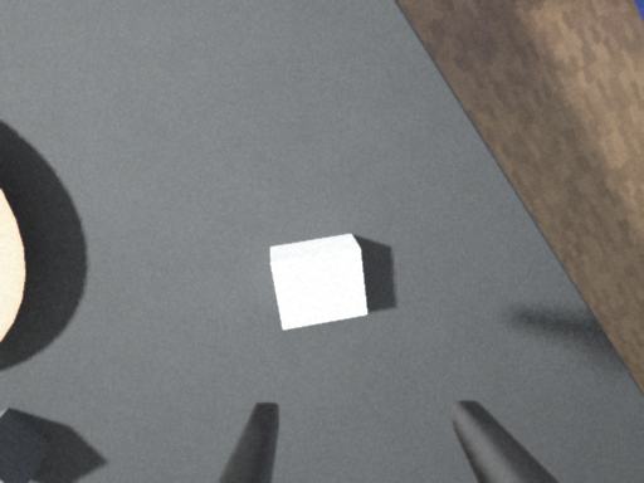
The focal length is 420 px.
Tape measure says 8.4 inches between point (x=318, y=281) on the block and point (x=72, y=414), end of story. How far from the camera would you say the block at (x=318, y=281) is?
Approximately 10.7 inches.
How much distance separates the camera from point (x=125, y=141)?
Approximately 10.1 inches.
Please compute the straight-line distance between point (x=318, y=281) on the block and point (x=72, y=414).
8.4 inches.
